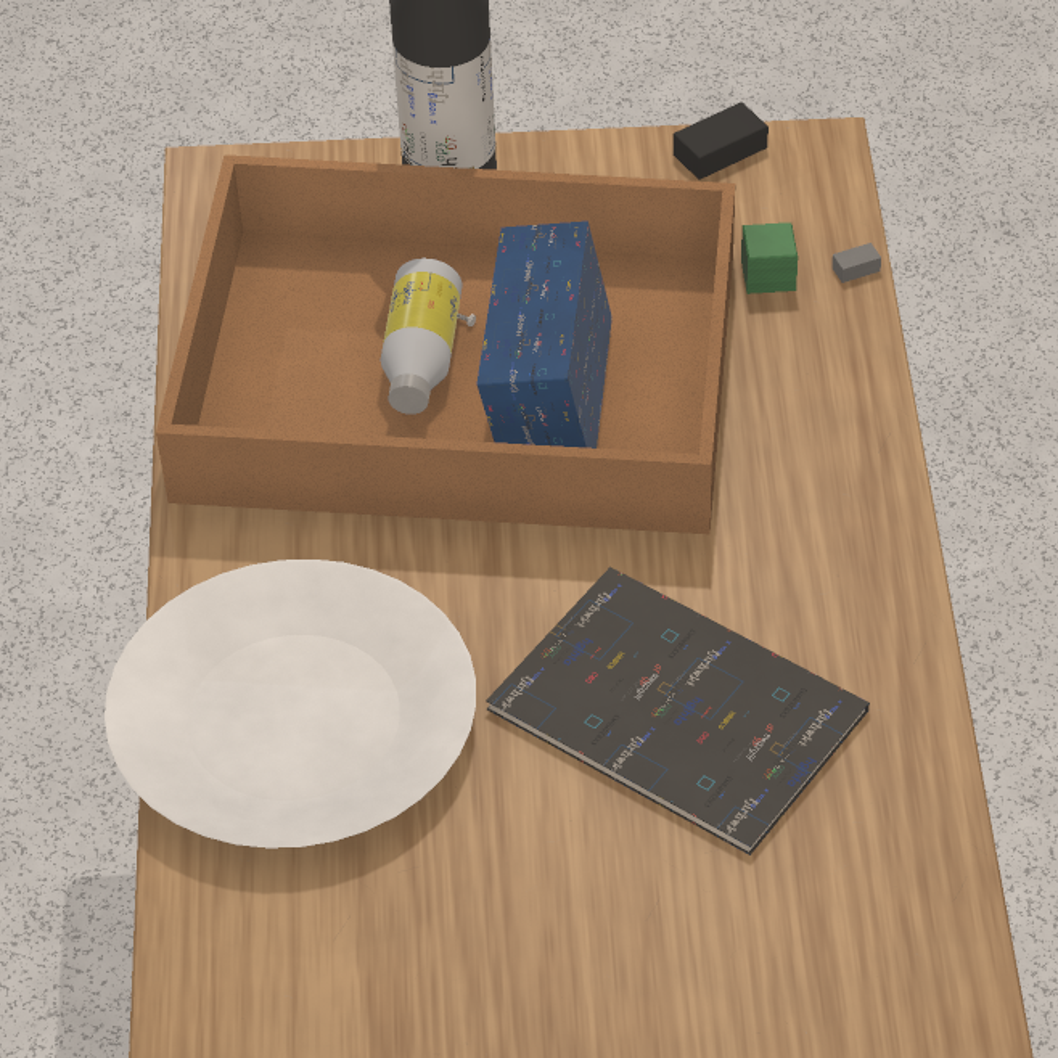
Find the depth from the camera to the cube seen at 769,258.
Approx. 2.4m.
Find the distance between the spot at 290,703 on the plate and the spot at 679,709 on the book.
Approx. 0.27m.
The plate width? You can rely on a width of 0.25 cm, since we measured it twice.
That 0.25 cm doesn't fit this picture. I'd estimate 0.25m.
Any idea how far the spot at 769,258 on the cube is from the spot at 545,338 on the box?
Approx. 0.24m.
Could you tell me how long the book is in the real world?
Approx. 0.22m.
